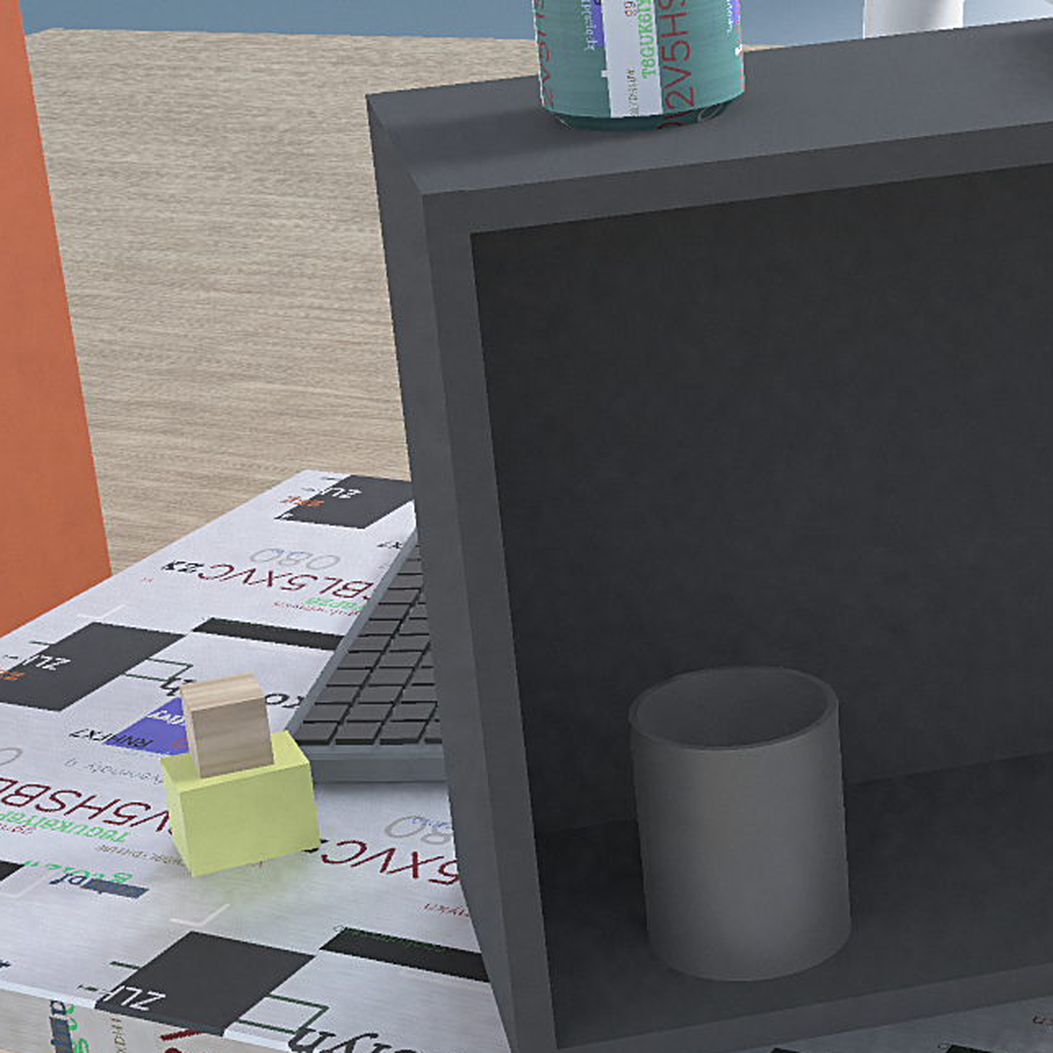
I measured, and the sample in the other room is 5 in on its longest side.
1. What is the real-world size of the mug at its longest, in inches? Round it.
4
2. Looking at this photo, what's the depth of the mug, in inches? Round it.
37
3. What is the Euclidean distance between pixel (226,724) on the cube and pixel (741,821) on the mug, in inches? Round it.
10
